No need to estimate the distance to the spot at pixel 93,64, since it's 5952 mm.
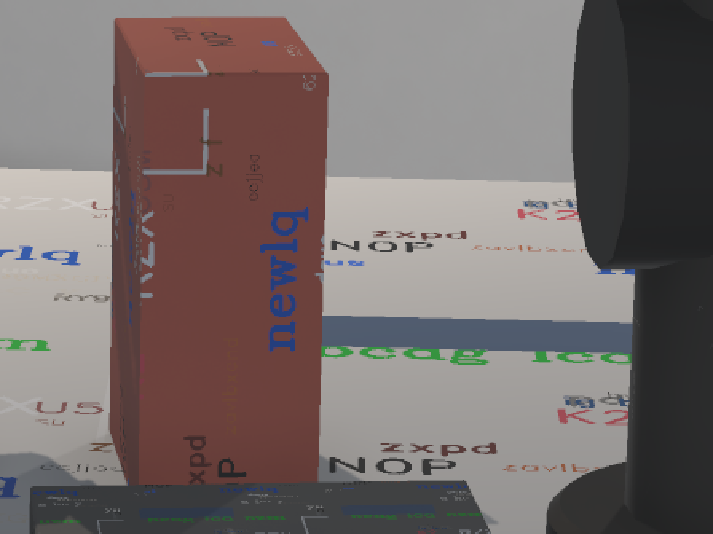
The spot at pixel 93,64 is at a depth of 5952 mm.
